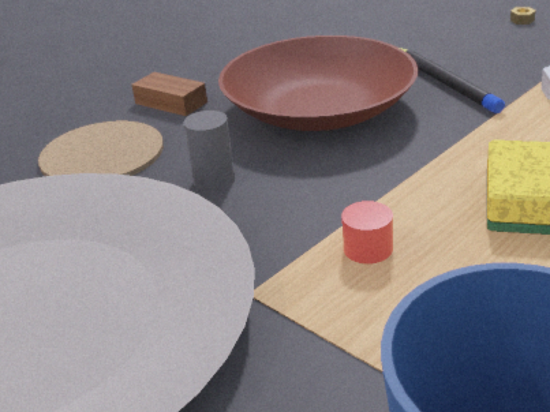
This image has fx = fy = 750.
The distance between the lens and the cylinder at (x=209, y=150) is 18 inches.
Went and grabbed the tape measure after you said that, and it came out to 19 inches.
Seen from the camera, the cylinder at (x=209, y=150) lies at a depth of 19 inches.
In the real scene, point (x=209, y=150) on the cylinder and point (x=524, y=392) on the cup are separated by 11 inches, point to point.
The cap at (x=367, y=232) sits 16 inches from the camera.
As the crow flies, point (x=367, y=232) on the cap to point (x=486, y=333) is 6 inches.
